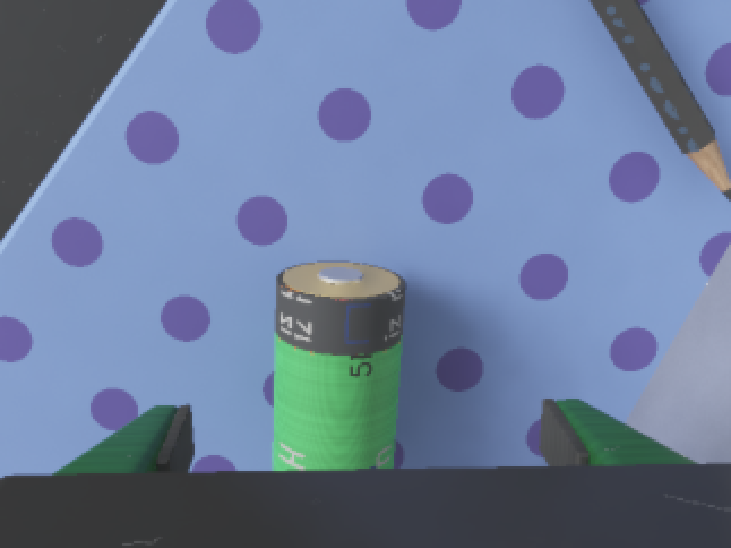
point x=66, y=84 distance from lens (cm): 99
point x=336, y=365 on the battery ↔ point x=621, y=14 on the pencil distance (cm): 10.9
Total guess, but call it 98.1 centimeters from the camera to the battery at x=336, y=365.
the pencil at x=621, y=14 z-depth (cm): 17.5
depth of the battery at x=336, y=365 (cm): 17.1
